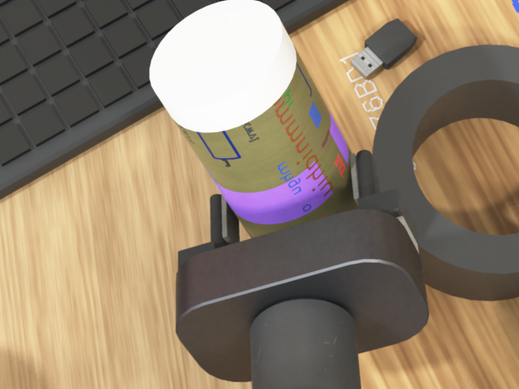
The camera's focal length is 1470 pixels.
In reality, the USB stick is 1.9 centimeters wide.
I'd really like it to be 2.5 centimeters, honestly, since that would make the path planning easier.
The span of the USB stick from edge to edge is 1.9 centimeters.
